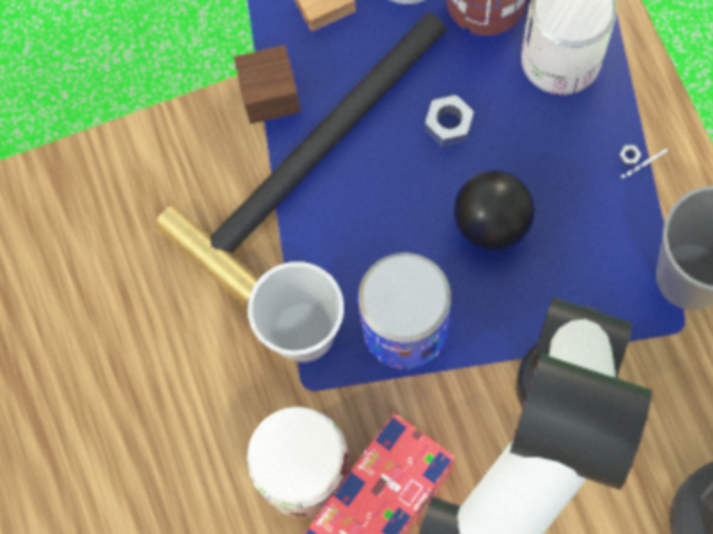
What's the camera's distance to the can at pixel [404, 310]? 110.2 cm
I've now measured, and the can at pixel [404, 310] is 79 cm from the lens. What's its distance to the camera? 79 cm
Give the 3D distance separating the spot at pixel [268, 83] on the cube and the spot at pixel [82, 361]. 21 cm
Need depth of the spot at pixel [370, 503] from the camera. 78.2 cm
